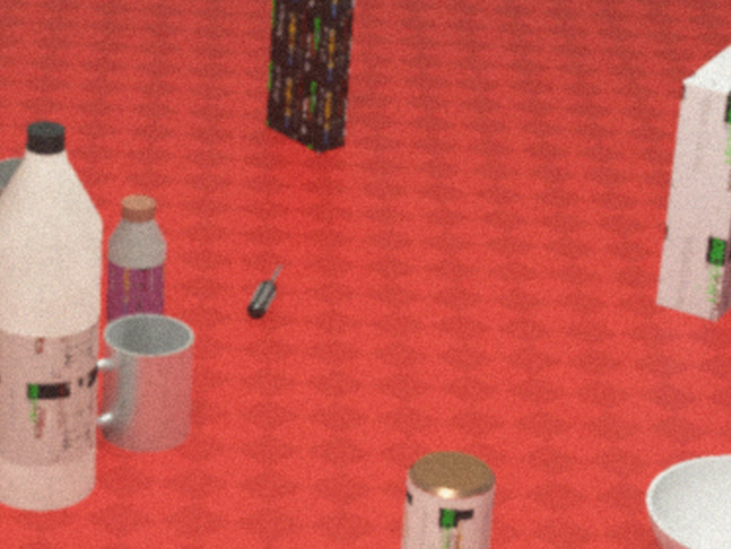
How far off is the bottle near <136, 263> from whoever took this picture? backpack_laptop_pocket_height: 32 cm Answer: about 242 cm
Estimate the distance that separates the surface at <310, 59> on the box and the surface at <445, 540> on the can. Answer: about 90 cm
